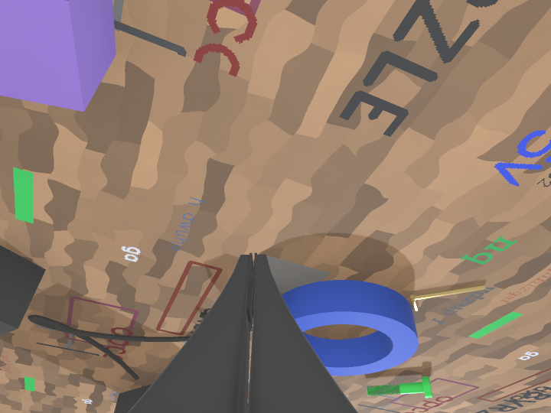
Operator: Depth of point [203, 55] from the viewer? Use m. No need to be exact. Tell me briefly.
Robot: Maybe 0.18 metres.
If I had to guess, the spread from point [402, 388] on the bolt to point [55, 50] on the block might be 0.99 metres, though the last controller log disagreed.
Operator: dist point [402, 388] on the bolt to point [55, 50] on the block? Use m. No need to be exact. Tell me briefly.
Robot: Around 0.41 metres.
